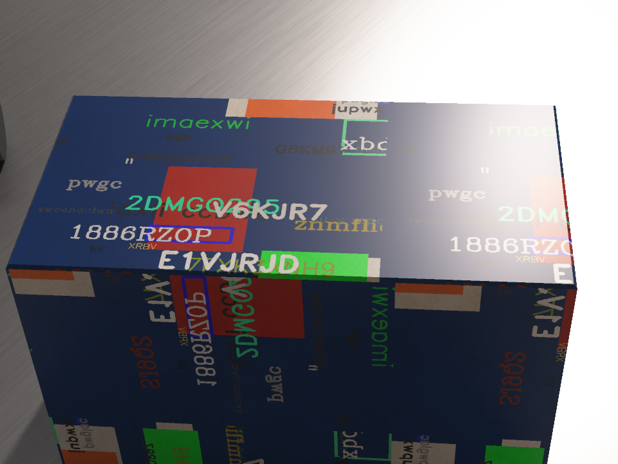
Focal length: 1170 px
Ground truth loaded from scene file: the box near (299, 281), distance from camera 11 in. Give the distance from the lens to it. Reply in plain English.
The depth is 11 in.
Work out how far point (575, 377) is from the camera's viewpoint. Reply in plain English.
14.1 in.
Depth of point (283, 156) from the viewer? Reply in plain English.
That's 12.3 in.
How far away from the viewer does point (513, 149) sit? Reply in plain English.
Depth: 12.2 in.
